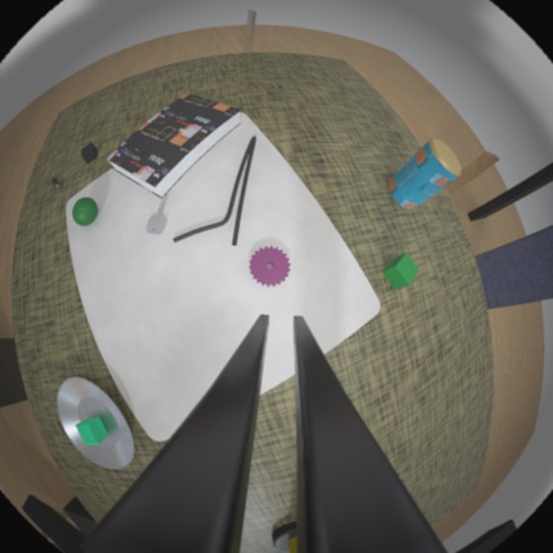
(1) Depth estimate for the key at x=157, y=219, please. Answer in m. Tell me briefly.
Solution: Looks like 0.247 m.
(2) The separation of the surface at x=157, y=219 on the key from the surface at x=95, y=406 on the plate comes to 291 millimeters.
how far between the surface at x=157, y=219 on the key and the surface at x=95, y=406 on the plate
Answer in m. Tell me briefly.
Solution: Based on your figure, 0.291 m.
